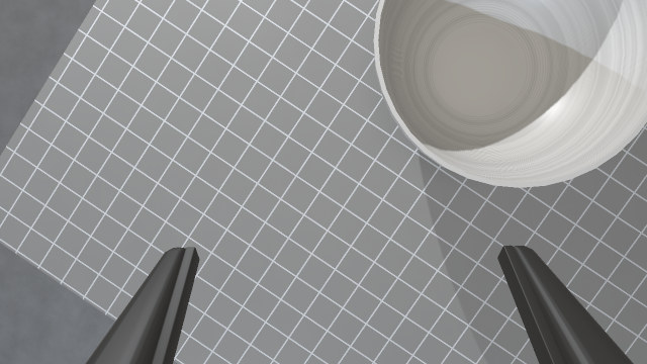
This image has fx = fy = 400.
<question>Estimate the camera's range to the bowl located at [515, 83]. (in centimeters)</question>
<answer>33.6 cm</answer>
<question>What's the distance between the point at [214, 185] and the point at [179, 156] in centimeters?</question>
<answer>4.1 cm</answer>
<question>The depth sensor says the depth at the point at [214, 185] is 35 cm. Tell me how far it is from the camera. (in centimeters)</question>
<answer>35 cm</answer>
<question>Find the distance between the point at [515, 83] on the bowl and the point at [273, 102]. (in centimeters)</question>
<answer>20.4 cm</answer>
